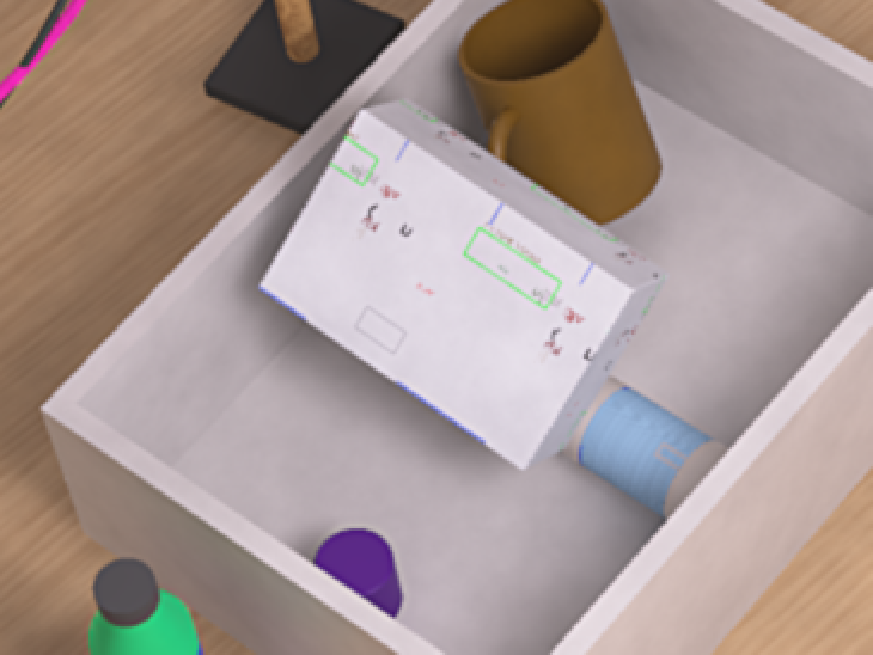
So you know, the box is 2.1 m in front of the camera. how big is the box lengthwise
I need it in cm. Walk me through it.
Distance ≈ 210.0 cm (from the question)
Opposite edges: (318, 186), (606, 378)
Size in the image = √((606 − 318)² + (378 − 186)²) = 346 px
Focal length ≈ 4320 px
Physical size = distance × size in the image ÷ focal length = 210.0 × 346 ÷ 4320 = 16.8 cm
